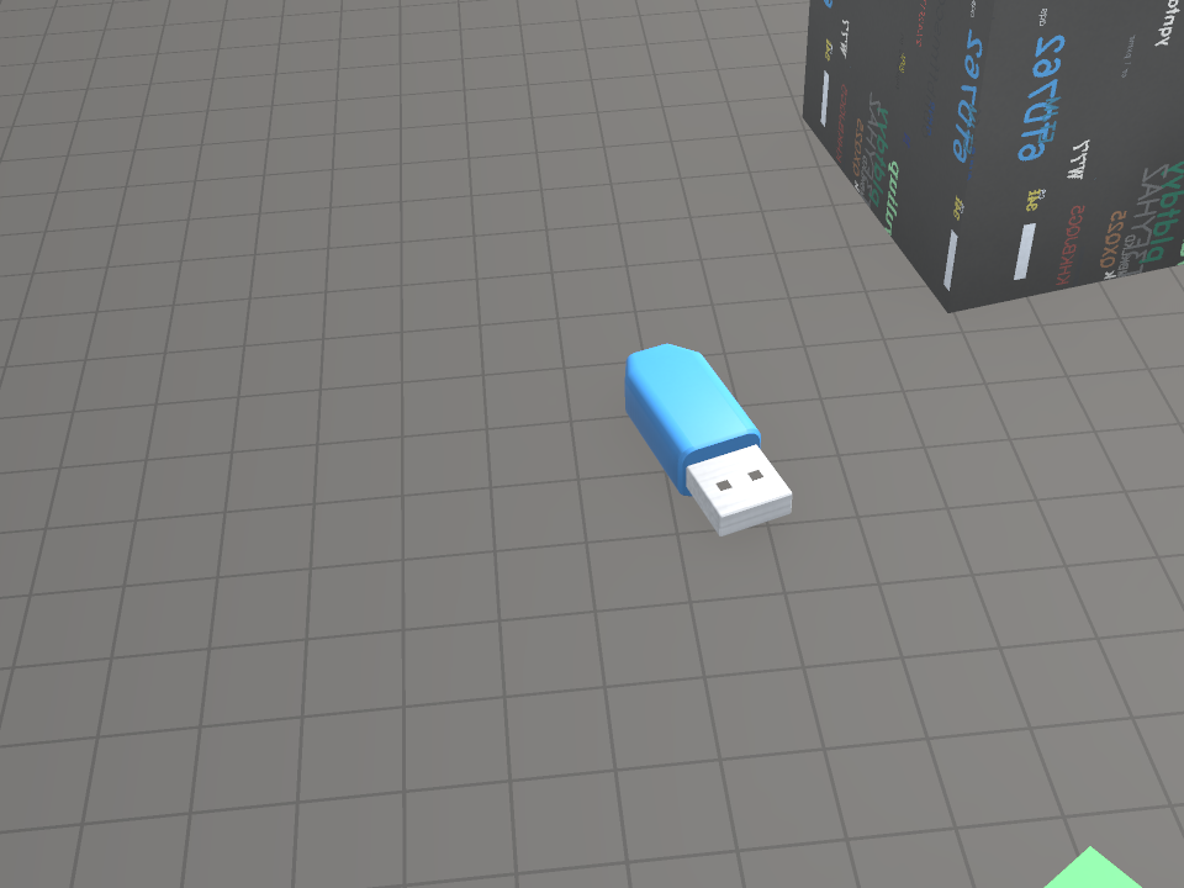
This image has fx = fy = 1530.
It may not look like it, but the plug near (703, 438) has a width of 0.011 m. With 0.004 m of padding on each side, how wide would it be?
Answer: 0.019 m
